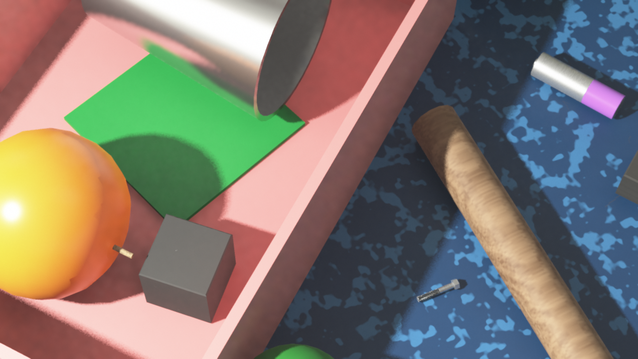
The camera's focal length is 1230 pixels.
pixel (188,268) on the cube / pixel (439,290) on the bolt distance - 125 mm
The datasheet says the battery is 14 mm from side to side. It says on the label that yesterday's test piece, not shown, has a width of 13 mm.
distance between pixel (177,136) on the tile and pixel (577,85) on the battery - 211 mm
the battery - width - 14 mm
